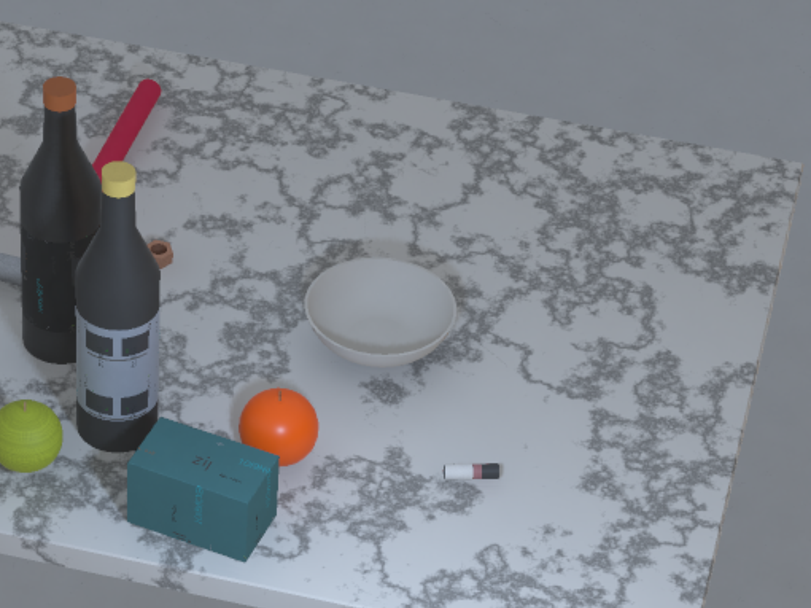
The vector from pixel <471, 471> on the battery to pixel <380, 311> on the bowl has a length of 0.24 metres.
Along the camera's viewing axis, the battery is 3.11 metres out.
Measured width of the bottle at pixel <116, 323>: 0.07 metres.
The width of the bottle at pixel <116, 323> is 0.07 metres.
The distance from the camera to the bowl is 3.1 metres.
